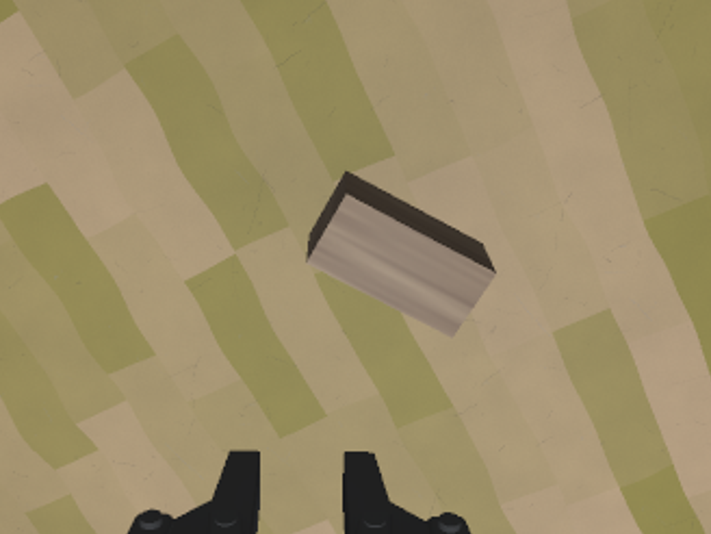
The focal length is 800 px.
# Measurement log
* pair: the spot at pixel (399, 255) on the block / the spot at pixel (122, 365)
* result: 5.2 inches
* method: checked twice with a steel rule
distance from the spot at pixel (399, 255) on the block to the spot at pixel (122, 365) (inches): 5.2
